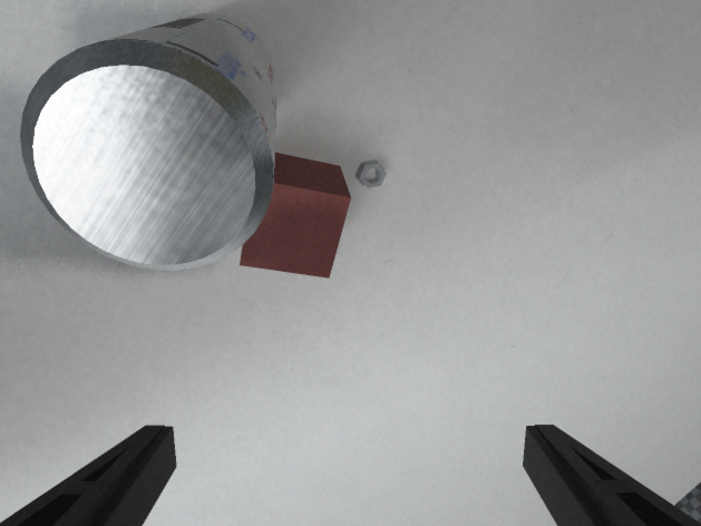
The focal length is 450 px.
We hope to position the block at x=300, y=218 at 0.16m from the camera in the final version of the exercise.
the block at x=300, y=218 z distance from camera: 0.206m
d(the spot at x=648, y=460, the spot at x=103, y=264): 0.508m
